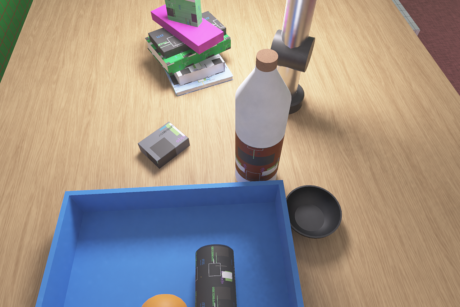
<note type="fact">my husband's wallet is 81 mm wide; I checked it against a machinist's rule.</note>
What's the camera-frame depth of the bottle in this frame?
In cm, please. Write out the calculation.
Physical size ≈ 8.2 cm
Opposite edges: (235, 115), (288, 115)
Size in the image = 288 − 235 = 53 px
Focal length ≈ 330 px
Depth = focal length × physical size ÷ size in the image = 330 × 8.2 ÷ 53 = 51.1 cm
